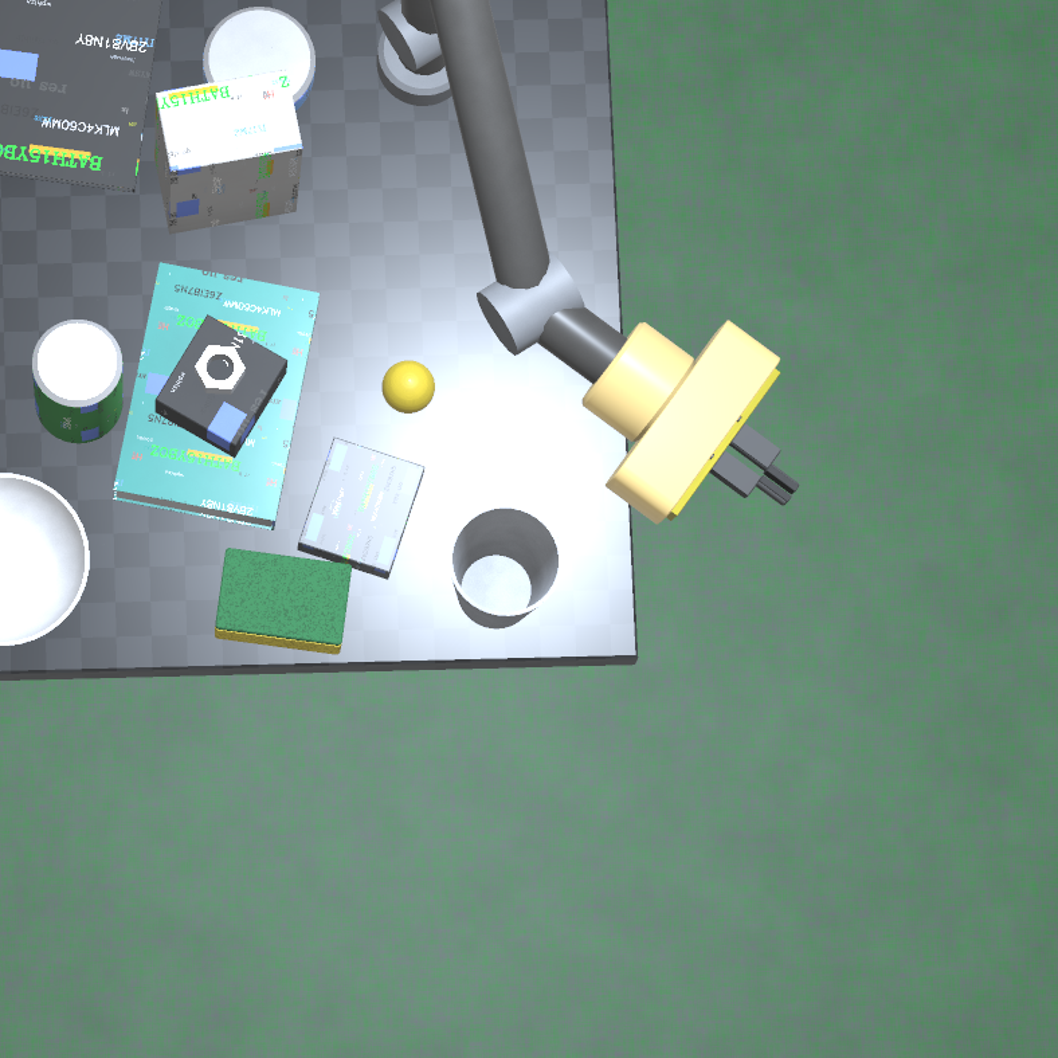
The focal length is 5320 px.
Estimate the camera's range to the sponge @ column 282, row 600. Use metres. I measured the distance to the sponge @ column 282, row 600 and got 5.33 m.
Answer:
That's given as 5.33 m.
